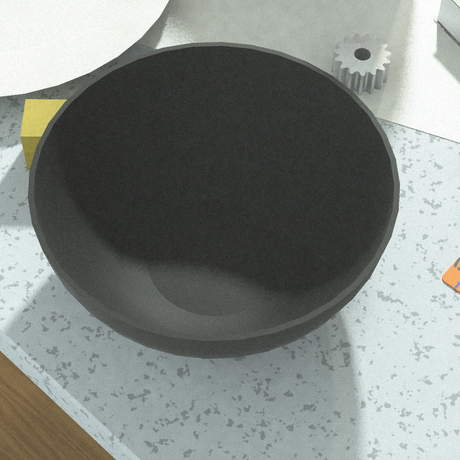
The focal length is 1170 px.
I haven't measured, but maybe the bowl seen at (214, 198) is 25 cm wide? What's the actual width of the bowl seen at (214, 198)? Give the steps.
Depth ≈ 59.5 cm
Edges: (54, 115), (368, 278)
Apparent size = √((368 - 54)² + (278 - 115)²) = 354 px
True size = depth · apparent size / focal length = 59.5 · 354 / 1170 = 18.0 cm
